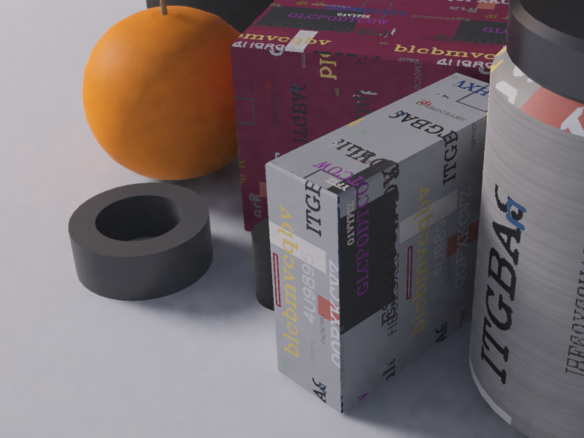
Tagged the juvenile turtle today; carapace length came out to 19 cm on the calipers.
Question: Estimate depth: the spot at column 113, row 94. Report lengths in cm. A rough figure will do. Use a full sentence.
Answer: The distance between the lens and the spot at column 113, row 94 is 37 cm.

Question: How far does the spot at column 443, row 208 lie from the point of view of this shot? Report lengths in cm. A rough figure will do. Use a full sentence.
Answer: The z-distance from the camera to the spot at column 443, row 208 is 28 cm.

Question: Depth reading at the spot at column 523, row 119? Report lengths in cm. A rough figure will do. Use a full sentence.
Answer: The spot at column 523, row 119 is at a depth of 23 cm.

